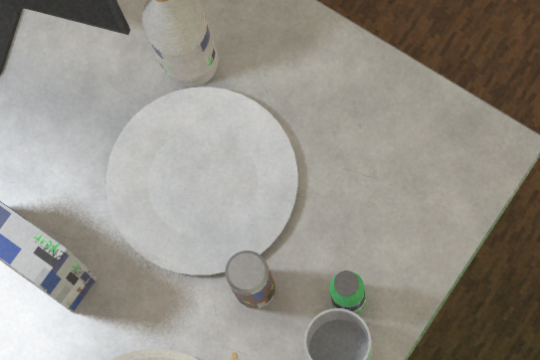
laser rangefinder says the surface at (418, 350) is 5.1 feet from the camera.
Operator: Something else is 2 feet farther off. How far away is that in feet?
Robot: 7.1 feet.
